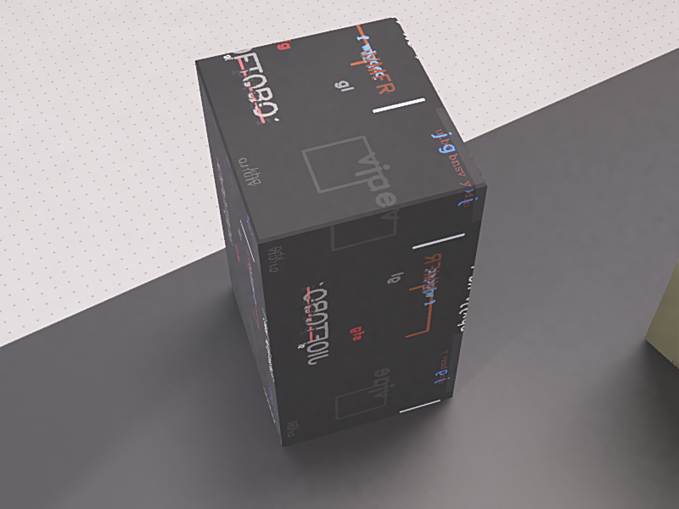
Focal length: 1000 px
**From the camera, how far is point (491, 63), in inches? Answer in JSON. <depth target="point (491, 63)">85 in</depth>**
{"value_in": 85}

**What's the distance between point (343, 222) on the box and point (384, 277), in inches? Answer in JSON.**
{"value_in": 1.6}

